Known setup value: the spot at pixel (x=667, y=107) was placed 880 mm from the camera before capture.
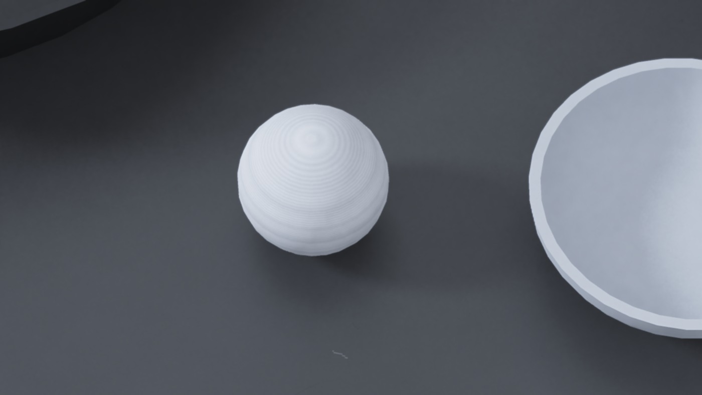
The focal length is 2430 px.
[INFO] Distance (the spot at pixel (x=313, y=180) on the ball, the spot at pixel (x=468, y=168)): 82 mm
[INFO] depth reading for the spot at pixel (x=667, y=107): 880 mm
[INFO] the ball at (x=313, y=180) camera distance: 826 mm
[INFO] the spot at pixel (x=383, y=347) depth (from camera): 847 mm
